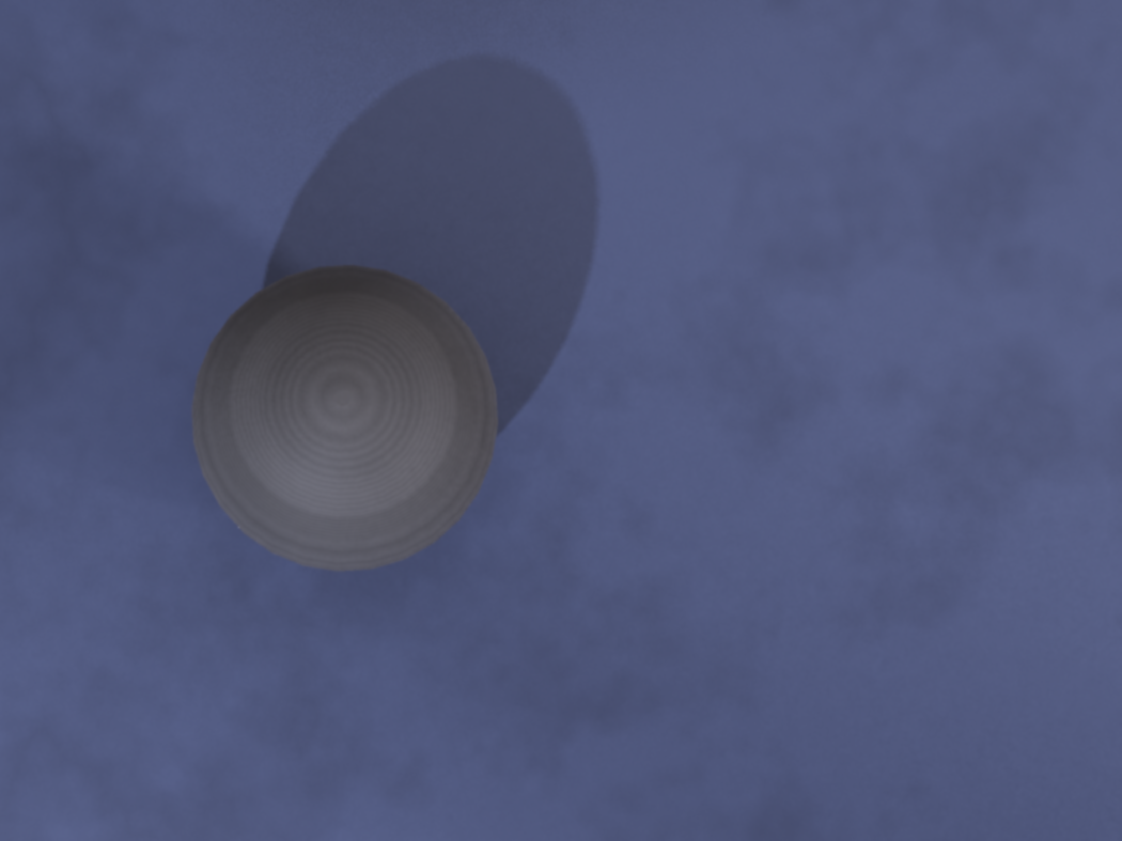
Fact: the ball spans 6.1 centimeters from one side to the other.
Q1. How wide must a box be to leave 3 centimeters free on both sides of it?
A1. 12.1 centimeters

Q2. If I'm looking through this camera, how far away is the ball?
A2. 54.1 centimeters

